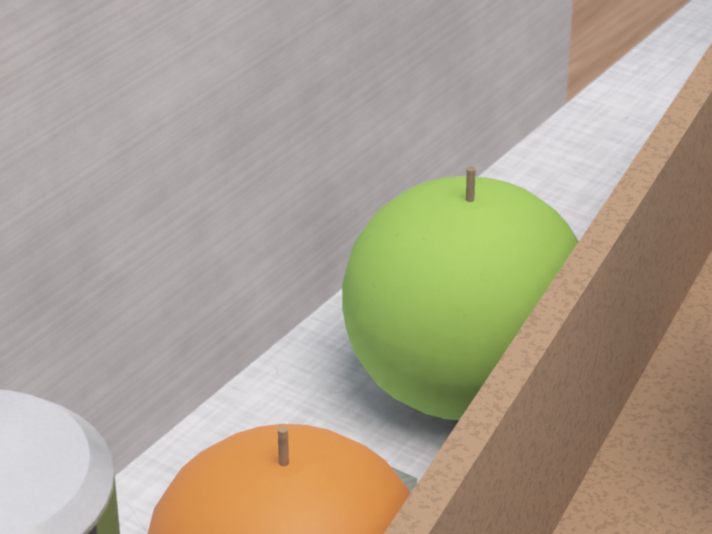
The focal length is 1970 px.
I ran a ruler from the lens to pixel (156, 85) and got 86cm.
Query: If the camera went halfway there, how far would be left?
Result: 43cm
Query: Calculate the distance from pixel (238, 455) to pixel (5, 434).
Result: 11.4cm
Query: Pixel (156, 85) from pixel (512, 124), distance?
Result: 36.1cm
